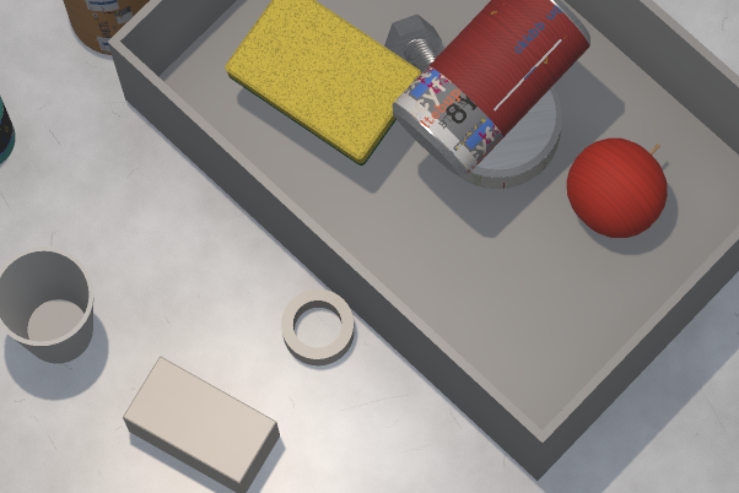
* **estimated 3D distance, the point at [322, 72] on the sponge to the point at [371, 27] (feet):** 0.3
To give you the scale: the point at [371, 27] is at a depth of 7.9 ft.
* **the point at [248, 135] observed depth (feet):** 7.8
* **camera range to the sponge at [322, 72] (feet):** 7.6
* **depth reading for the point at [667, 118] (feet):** 7.8
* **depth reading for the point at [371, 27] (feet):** 7.9
